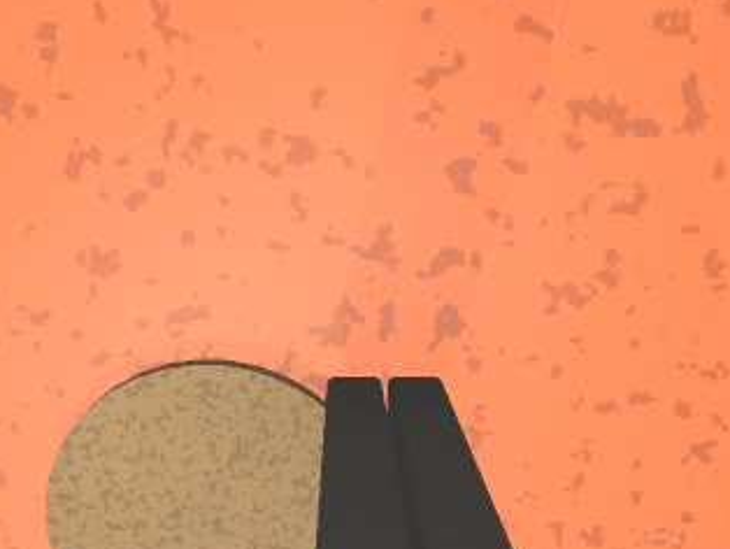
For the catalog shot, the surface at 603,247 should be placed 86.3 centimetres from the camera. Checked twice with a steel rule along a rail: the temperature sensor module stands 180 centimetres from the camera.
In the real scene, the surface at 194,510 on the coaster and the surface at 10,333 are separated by 6.7 centimetres, point to point.
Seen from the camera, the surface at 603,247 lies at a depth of 14.6 centimetres.
